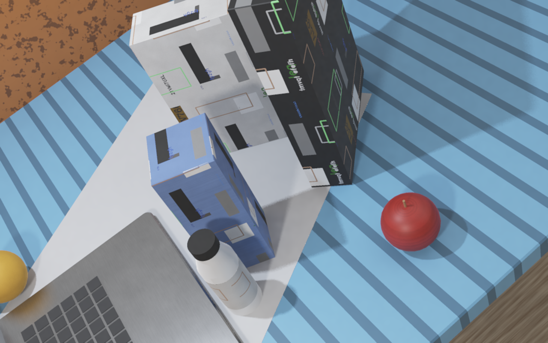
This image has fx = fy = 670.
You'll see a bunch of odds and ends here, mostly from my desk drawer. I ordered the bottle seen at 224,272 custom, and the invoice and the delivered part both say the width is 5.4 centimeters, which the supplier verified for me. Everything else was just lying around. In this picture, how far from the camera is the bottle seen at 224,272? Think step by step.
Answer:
Actual size ≈ 5.4 cm, as given
Opposite edges: (208, 284), (239, 259)
Apparent size = √((239 − 208)² + (284 − 259)²) = 40 px
Distance from the camera = focal length × actual size ÷ apparent size = 670 × 5.4 ÷ 40 = 90.5 cm
